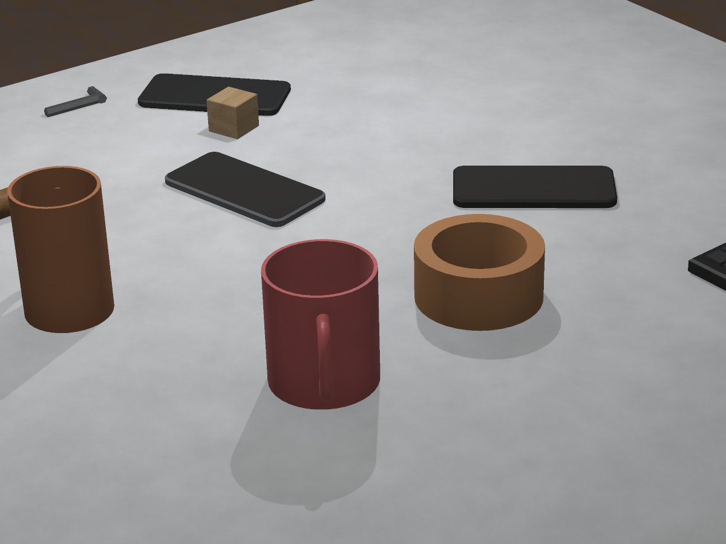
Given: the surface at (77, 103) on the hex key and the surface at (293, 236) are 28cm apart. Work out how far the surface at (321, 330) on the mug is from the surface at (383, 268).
20cm
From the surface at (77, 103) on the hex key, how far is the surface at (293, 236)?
28cm
